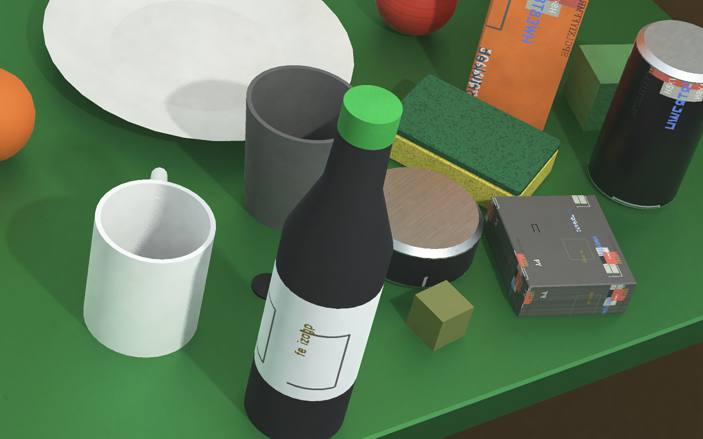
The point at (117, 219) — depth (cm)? 99.7 centimeters
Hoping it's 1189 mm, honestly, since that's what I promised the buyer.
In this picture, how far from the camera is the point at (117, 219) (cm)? 99.7 centimeters
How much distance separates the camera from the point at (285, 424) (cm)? 95.6 centimeters
